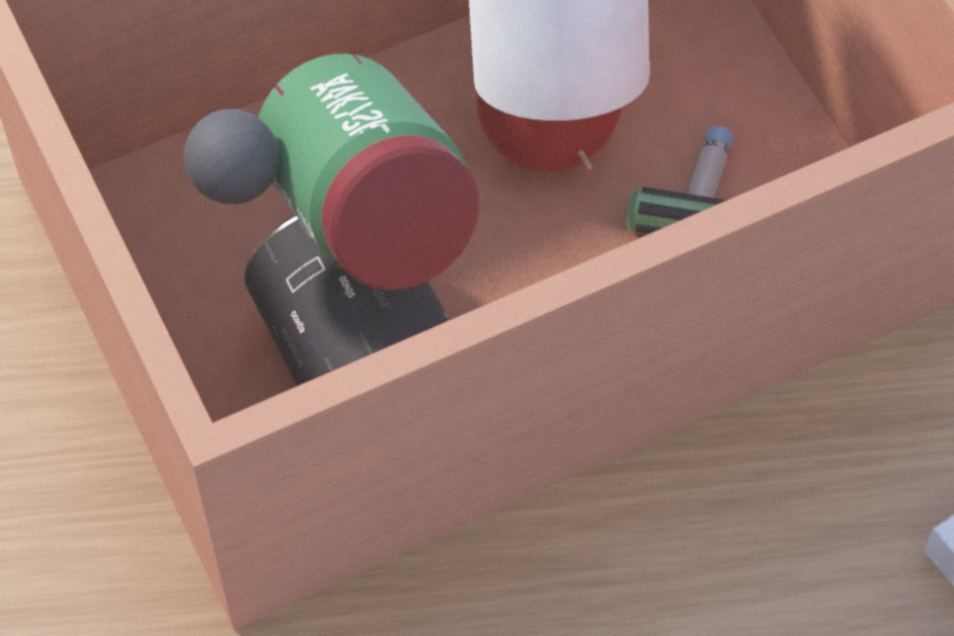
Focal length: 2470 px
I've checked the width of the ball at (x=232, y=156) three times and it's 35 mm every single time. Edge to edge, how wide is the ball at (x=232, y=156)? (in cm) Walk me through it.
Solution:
Physical span = 3.5 cm (given)
No estimate is needed, so the answer is 3.5 cm.
